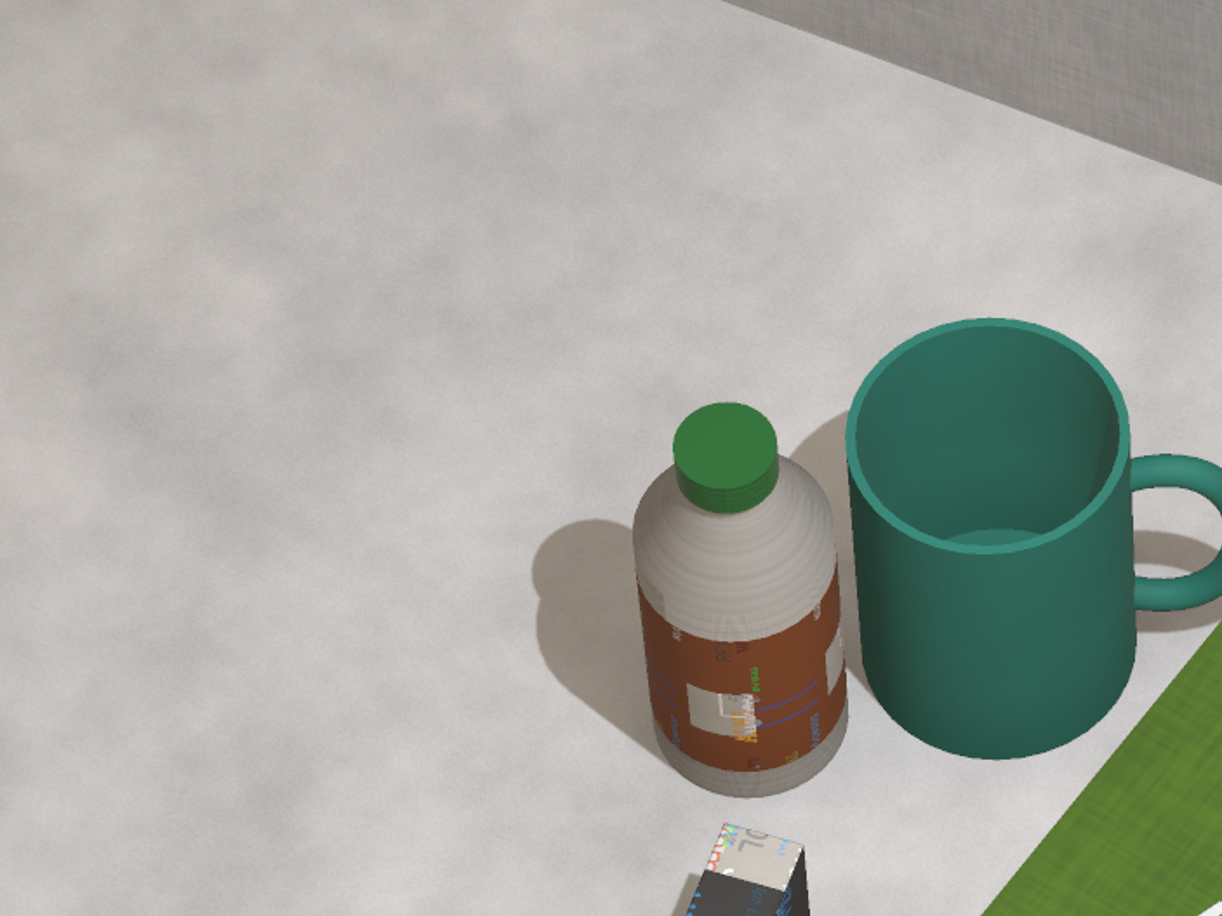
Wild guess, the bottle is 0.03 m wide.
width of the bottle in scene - 0.06 m
